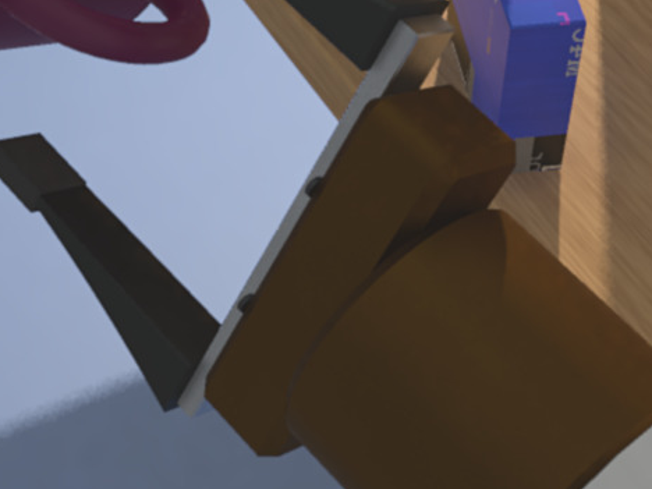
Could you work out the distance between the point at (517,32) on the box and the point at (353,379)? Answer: 28.7cm
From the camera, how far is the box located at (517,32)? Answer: 56.8cm
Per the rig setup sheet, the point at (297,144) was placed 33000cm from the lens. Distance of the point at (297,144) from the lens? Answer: I think there's been a mix-up: it looks like 160.4cm, not 33000cm.
